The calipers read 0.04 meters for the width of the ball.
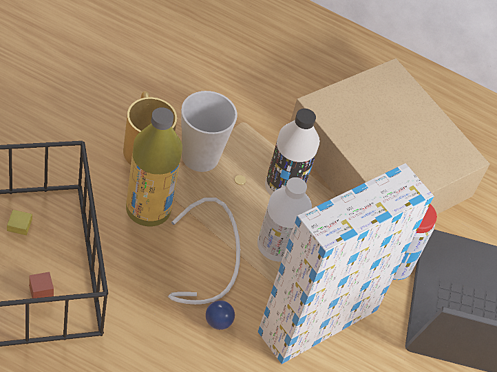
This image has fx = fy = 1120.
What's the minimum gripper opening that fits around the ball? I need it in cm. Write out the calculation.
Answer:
Physical size ~ 4.0 cm (your figure)
Answer: 4.0 cm
